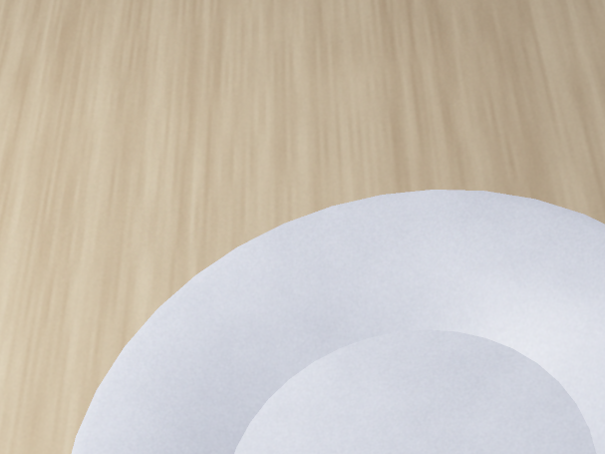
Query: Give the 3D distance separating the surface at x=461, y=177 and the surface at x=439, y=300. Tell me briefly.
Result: Straight line: 49 mm.
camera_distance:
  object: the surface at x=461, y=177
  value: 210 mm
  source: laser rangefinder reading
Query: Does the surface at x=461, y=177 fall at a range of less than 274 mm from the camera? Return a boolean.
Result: True
